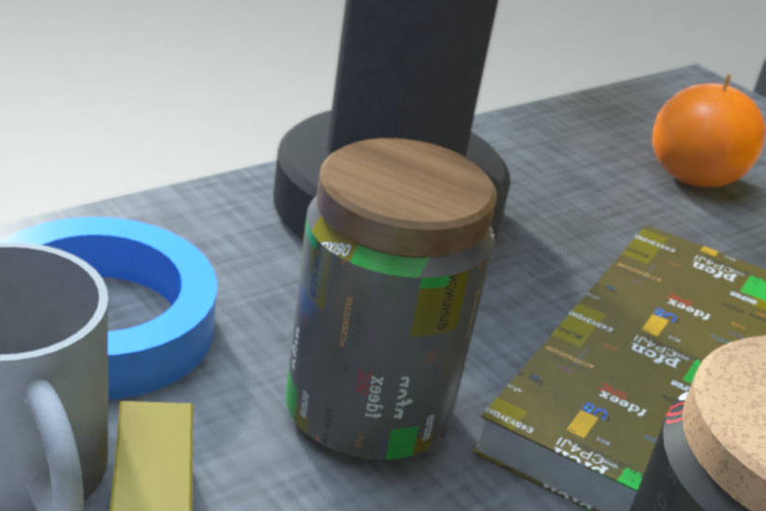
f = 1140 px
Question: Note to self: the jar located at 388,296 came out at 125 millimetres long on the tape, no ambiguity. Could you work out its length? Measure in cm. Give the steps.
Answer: Actual size ≈ 12.5 cm, as given
Answer: 12.5 cm
